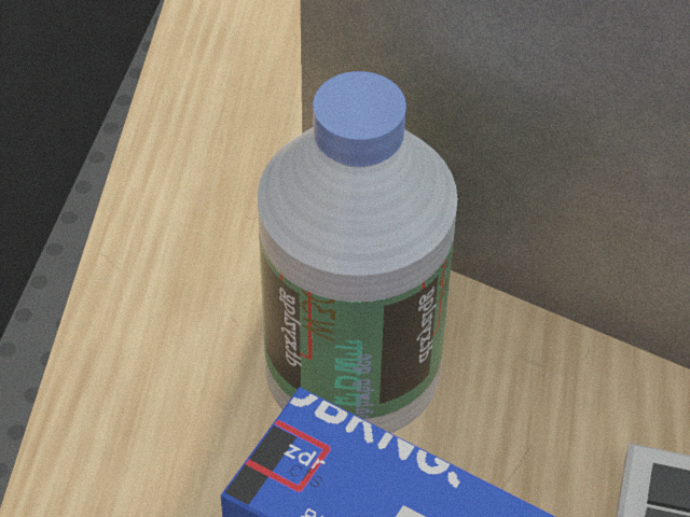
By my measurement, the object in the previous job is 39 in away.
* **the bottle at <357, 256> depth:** 22 in.
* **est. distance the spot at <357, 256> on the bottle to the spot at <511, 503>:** 6 in.
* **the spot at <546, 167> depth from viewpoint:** 24 in.
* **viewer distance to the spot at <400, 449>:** 17 in.
